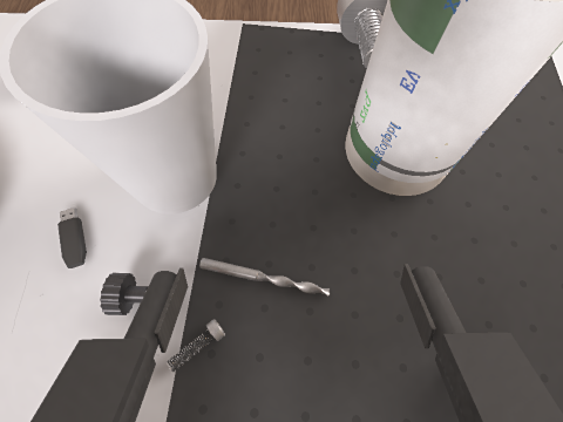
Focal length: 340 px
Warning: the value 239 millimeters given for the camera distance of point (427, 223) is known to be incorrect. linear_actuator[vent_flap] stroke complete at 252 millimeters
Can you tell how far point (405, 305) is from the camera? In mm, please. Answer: It's roughly 171 millimeters from the lens.
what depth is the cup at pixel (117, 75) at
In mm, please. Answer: I'd estimate 161 millimeters.
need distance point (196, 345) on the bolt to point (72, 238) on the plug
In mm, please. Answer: About 85 millimeters, straight-line.
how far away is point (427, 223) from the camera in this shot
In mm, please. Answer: About 190 millimeters.
